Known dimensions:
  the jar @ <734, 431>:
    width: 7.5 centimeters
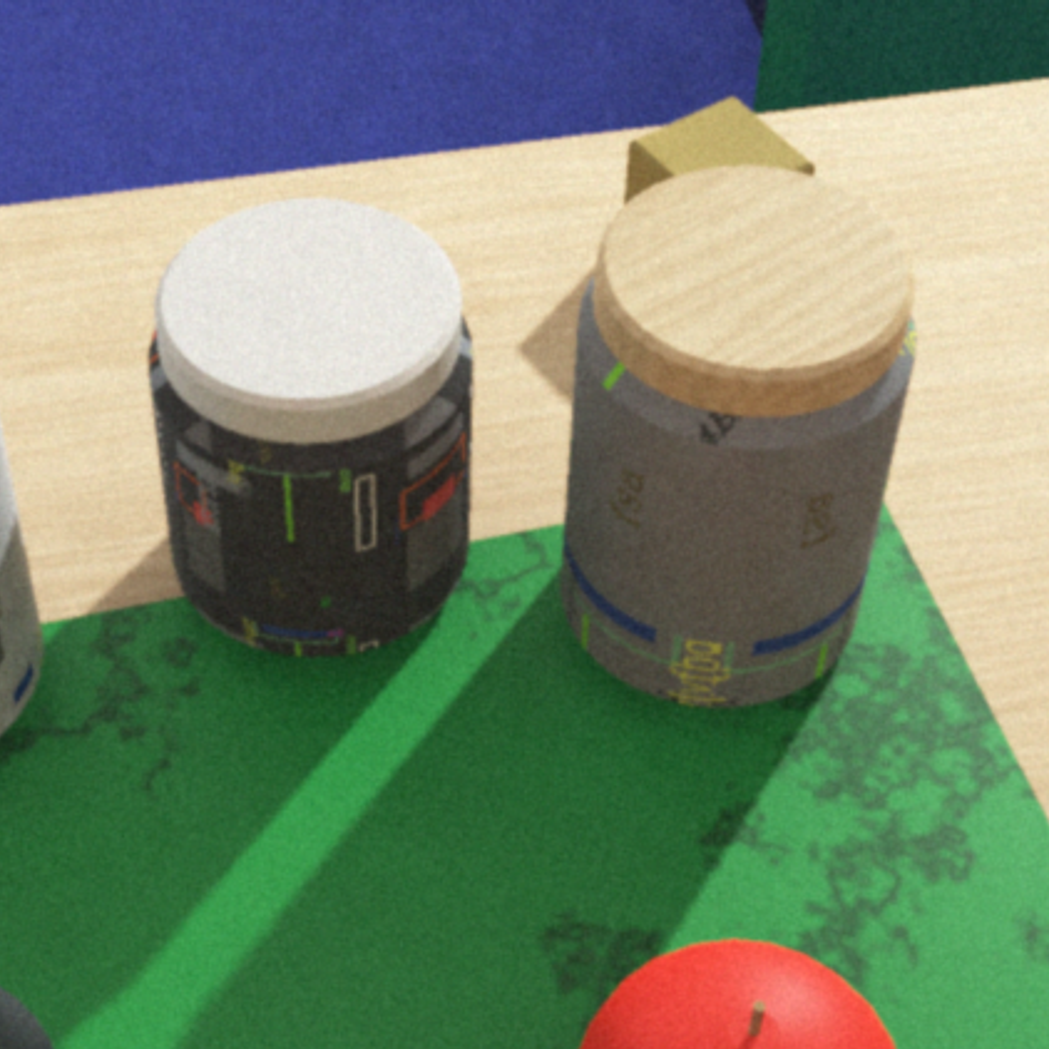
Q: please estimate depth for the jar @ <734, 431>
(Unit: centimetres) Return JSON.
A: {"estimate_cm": 51.9}
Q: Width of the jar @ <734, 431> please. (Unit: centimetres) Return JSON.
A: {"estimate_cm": 7.5}
